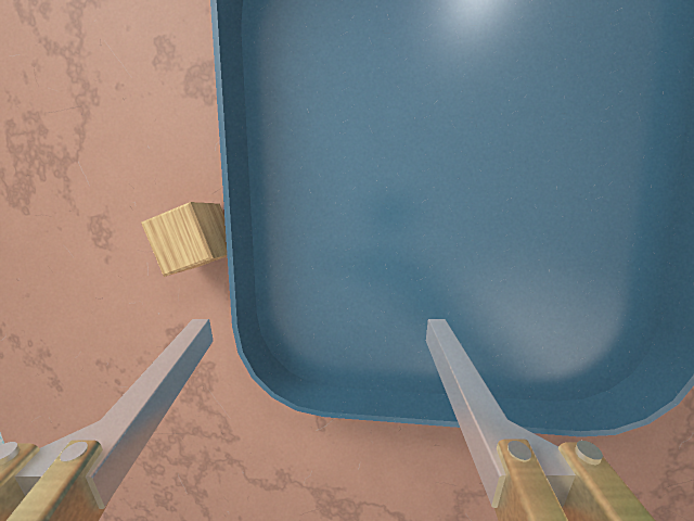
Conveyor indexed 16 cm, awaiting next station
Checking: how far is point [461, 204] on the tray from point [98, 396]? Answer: About 32.9 cm.
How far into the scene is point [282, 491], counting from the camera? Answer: About 25.7 cm.
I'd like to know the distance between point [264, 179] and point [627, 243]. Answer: About 23.5 cm.
